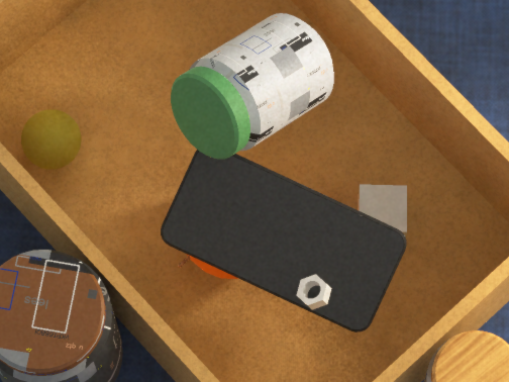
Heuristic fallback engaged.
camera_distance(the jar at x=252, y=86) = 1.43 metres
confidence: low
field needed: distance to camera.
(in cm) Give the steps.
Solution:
True size ≈ 11.3 cm
Edge pixels: (180, 130), (324, 43)
Apparent size = sqrt((324 - 180)^2 + (130 - 43)^2) = 168 px
Focal length ≈ 2380 px
Depth = focal length * true size / apparent size = 2380 * 11.3 / 168 = 160.1 cm
